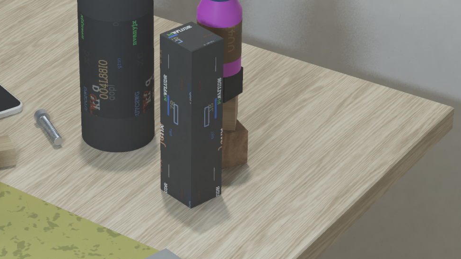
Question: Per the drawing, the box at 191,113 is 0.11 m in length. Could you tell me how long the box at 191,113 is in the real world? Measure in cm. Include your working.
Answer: Actual size ≈ 11.0 cm (your figure)
No estimate is needed, so the answer is 11.0 cm.
